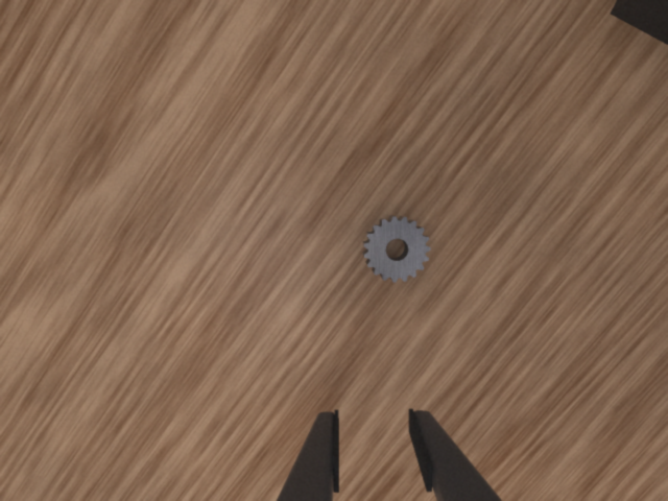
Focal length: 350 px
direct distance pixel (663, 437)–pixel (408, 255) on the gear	18 cm
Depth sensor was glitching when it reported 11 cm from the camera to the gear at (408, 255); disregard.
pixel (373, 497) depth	21 cm
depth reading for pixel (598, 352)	19 cm
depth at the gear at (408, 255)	18 cm
